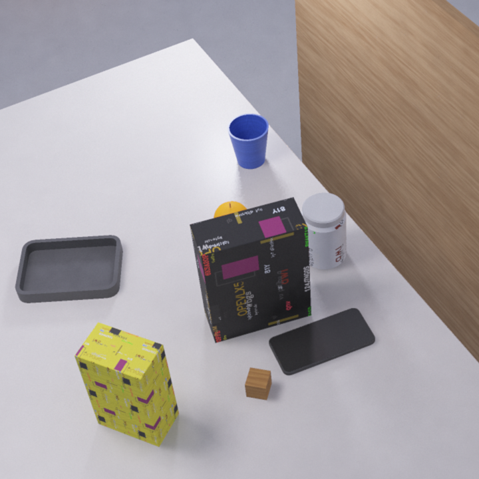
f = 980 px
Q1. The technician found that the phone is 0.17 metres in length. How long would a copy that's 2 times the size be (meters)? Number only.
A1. 0.34

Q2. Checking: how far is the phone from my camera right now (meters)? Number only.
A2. 1.66

